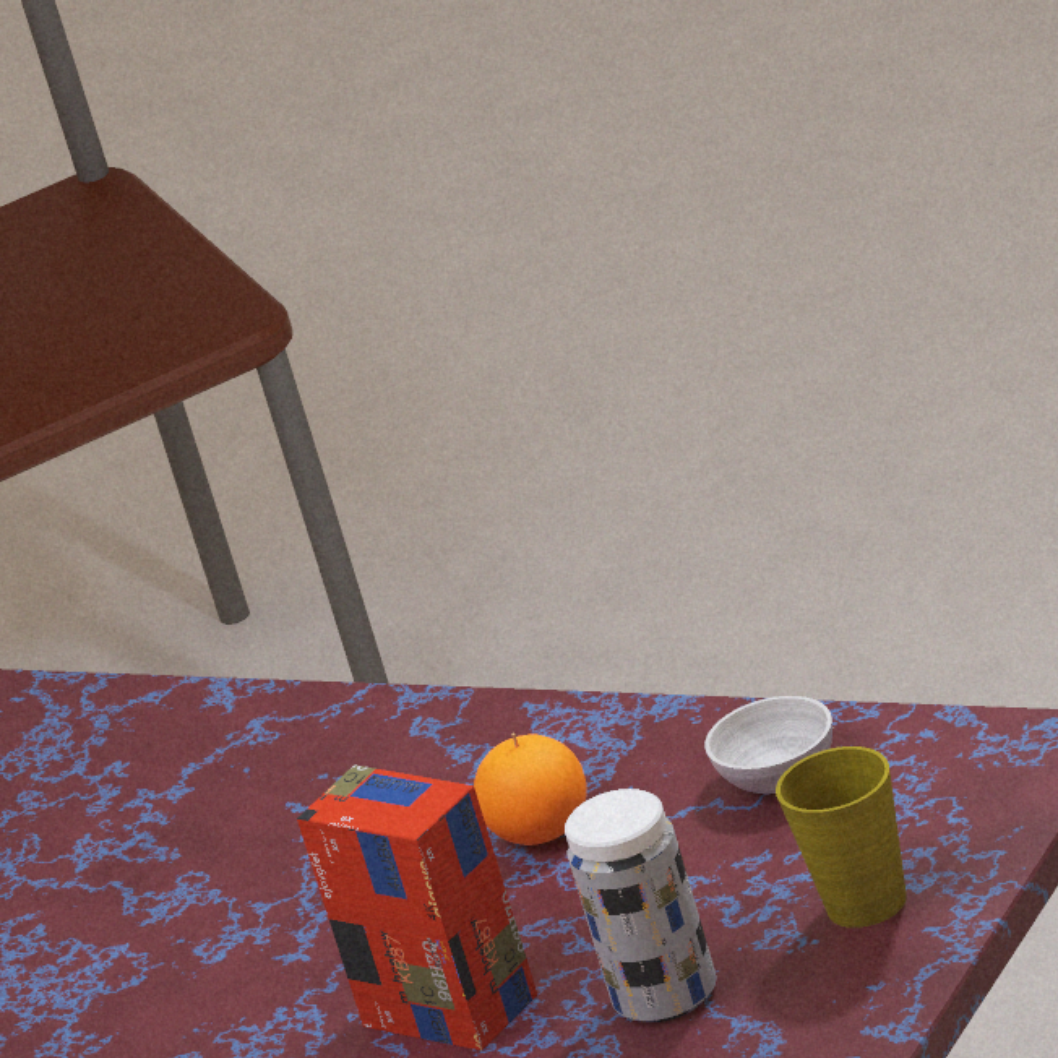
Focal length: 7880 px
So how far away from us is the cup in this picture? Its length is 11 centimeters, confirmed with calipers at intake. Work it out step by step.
Actual size = 11.0 cm, as given
Endpoints: (827, 750), (857, 926)
Apparent size = sqrt((857 - 827)^2 + (926 - 750)^2) = 179 px
Distance = focal length * actual size / apparent size = 7880 * 11.0 / 179 = 484.2 cm
